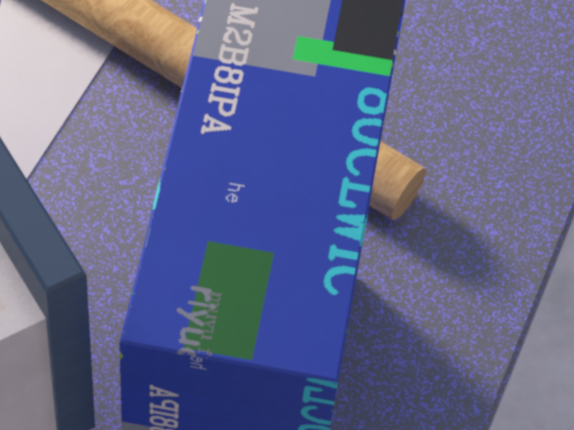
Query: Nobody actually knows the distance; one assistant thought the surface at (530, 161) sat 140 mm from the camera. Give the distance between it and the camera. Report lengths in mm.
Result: Approximately 813 mm.
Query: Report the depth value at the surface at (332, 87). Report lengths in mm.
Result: Approximately 573 mm.
